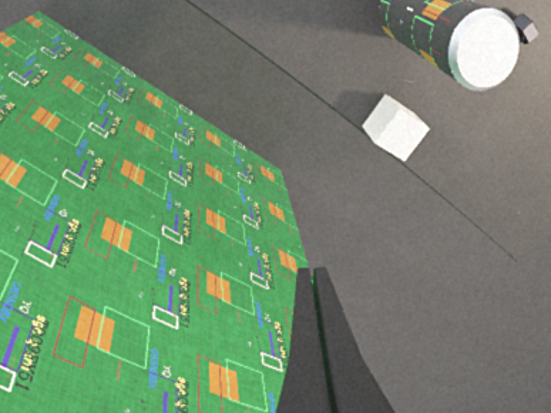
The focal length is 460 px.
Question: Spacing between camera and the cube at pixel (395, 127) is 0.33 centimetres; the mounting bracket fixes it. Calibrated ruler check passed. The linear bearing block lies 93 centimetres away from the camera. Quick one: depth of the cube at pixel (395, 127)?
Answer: About 37.8 centimetres, going by the photo. Is 0.33 centimetres a typo?

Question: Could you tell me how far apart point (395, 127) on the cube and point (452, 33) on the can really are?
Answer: 13.8 centimetres.

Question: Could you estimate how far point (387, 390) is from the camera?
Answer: 207.4 centimetres.

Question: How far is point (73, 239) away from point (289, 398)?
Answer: 55.2 centimetres.

